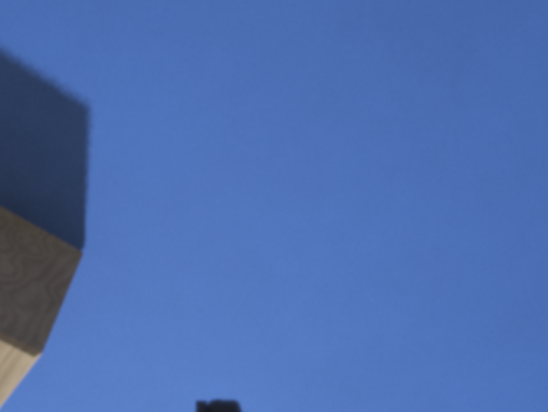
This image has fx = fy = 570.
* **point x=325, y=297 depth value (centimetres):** 18.5
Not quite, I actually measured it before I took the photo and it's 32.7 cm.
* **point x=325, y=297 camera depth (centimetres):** 32.7
